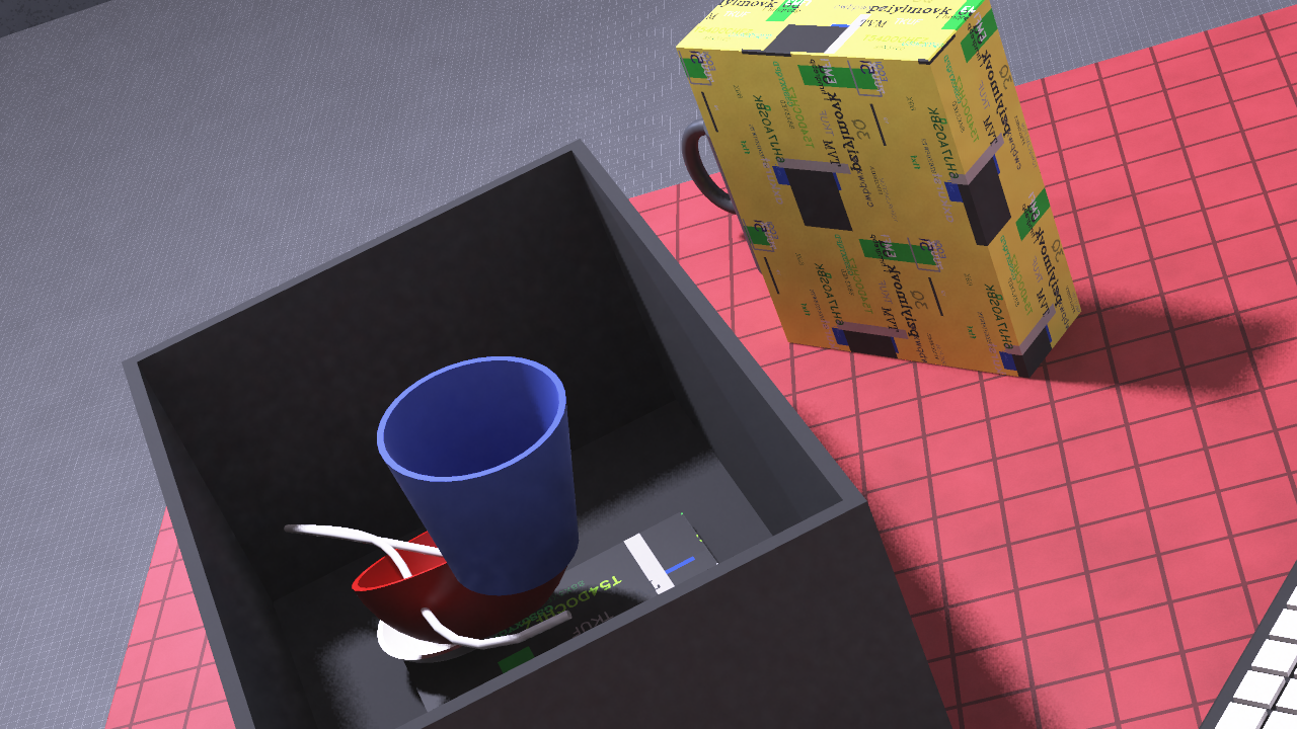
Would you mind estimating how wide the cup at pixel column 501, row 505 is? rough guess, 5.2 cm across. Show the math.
Depth ≈ 106.5 cm
Edges: (399, 485), (572, 469)
Size in the image = √((572 − 399)² + (485 − 469)²) = 174 px
Focal length ≈ 2480 px
Physical size = depth × size in the image ÷ focal length = 106.5 × 174 ÷ 2480 = 7.5 cm
